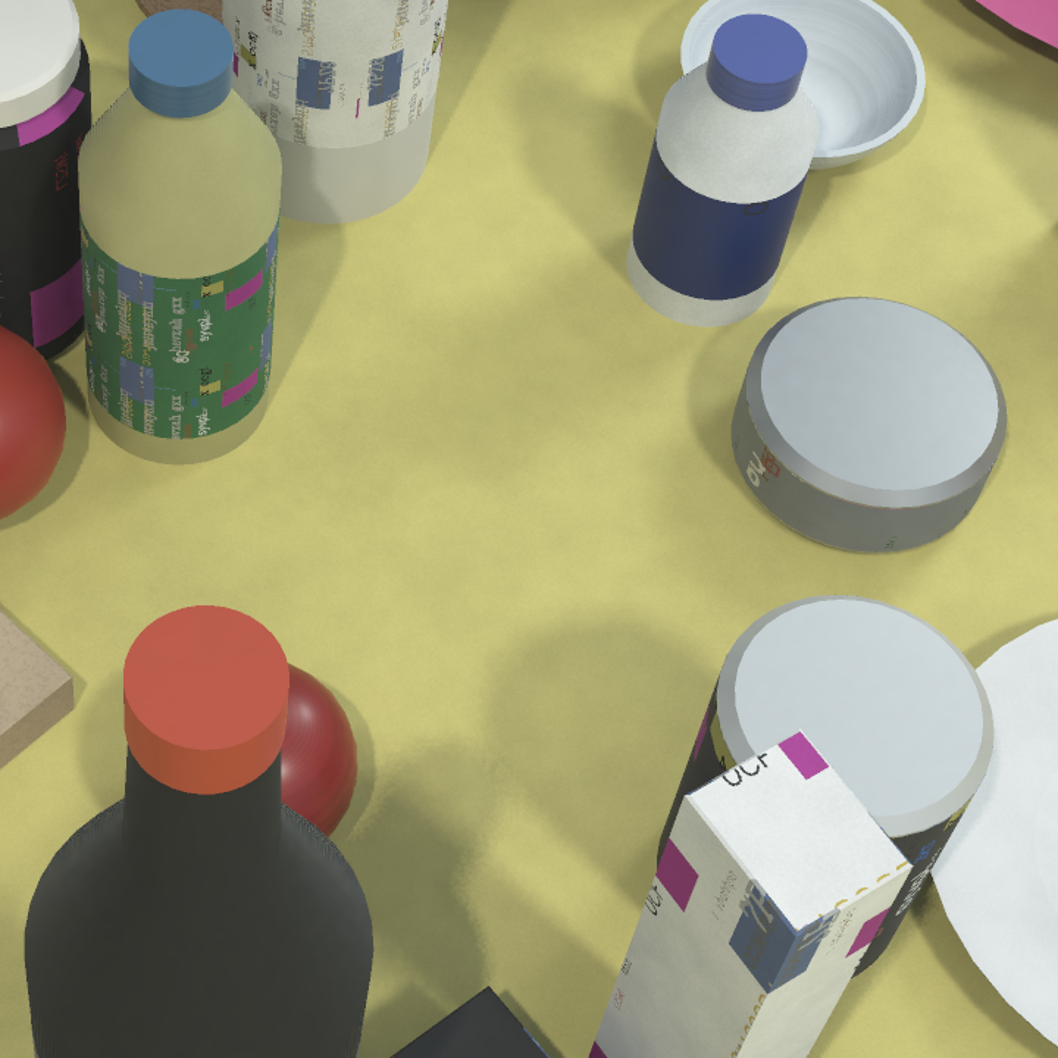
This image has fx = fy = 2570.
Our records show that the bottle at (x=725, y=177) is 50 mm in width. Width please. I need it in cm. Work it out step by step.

Real size = 5.0 cm (from the question)
So the width is 5.0 cm.
